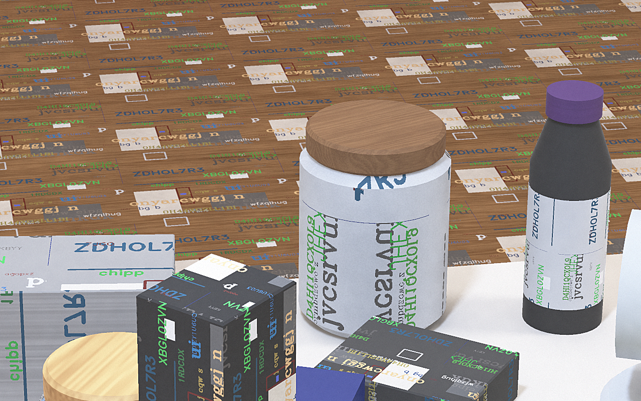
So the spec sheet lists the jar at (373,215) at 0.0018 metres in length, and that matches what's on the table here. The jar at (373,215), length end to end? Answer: I think there's been a mix-up: it looks like 0.12 metres, not 0.0018 metres.
